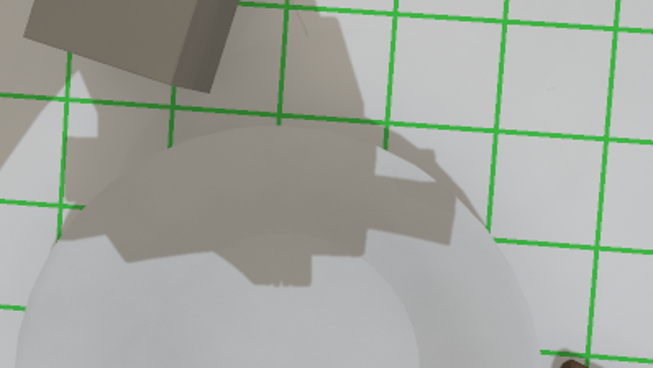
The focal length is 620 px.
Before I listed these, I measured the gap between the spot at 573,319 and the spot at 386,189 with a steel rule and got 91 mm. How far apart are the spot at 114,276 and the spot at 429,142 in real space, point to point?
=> Approximately 127 mm
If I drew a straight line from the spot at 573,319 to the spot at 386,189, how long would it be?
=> 91 mm
